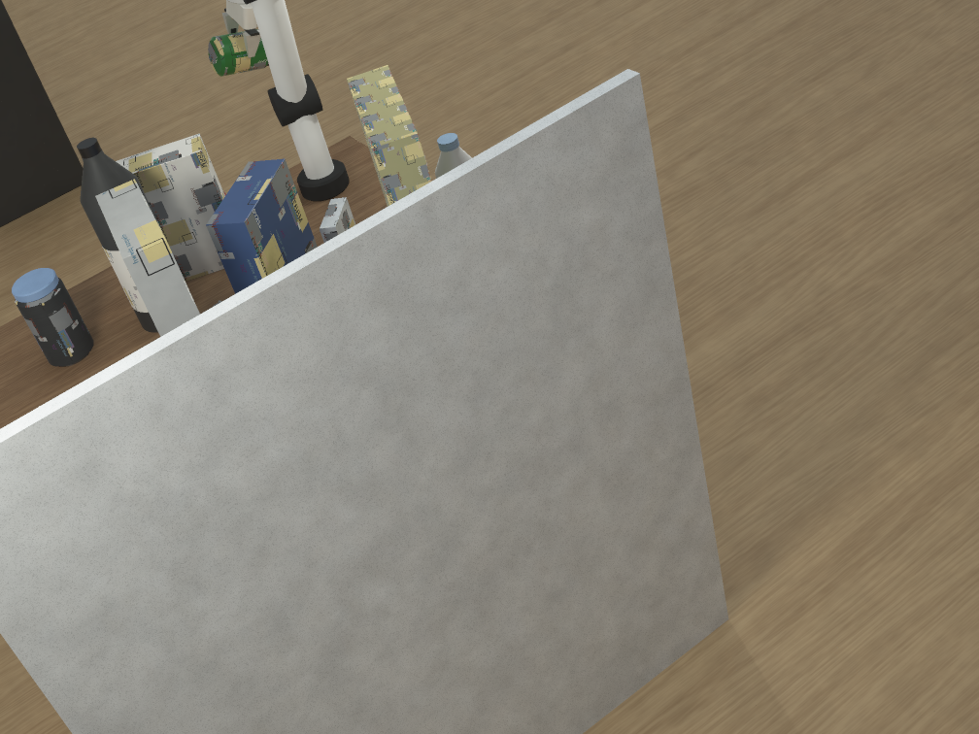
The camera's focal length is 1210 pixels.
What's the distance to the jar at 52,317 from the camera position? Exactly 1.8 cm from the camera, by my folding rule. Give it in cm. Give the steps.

1.8 cm can't be right, so I'll go by the picture.
True size ≈ 15.2 cm
Edges: (28, 272), (76, 362)
Apparent size = √((76 − 28)² + (362 − 272)²) = 102 px
Depth = focal length × true size ÷ apparent size = 1210 × 15.2 ÷ 102 = 180.3 cm
